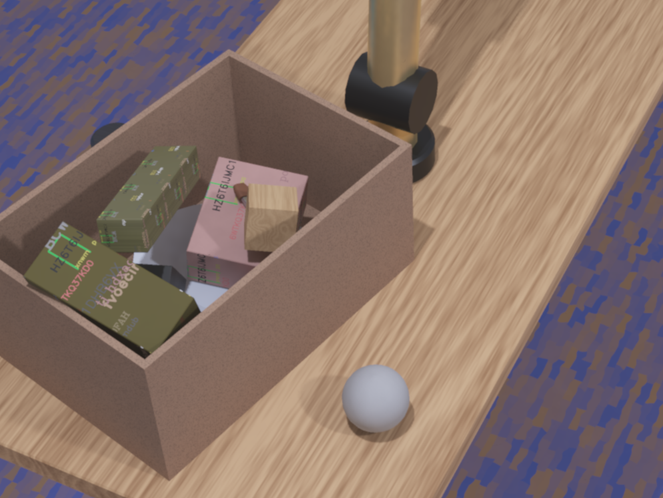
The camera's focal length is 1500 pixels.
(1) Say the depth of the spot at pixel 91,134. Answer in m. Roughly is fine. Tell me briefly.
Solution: Close to 3.3 m.
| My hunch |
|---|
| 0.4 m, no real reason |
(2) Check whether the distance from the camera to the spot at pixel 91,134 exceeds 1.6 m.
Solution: Yes.
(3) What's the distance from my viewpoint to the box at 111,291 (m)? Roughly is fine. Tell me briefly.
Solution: Around 1.4 m.
